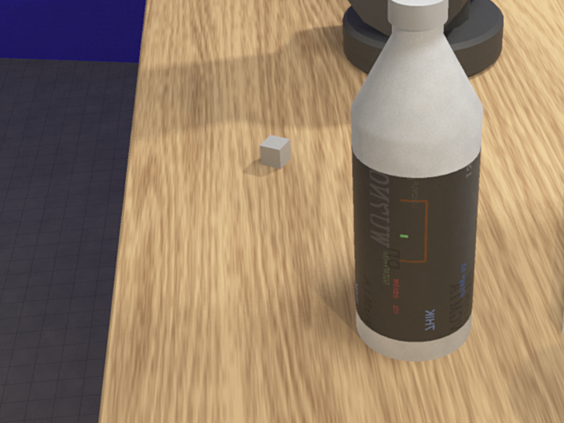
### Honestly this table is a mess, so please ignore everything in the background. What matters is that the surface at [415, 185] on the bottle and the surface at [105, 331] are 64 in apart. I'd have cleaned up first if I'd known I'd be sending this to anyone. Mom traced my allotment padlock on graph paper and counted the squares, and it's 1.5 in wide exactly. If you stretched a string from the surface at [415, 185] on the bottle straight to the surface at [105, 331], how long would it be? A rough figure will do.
64 in

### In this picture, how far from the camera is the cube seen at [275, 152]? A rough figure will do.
about 31 in

